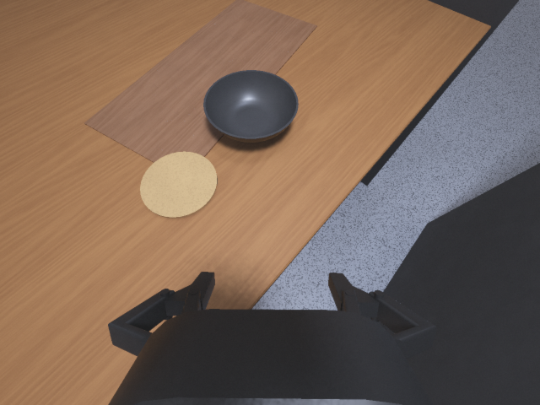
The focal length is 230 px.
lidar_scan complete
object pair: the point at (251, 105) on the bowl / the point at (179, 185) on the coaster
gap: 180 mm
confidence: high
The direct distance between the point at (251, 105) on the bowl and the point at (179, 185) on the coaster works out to 180 mm.
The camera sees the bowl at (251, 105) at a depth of 389 mm.
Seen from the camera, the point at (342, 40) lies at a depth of 484 mm.
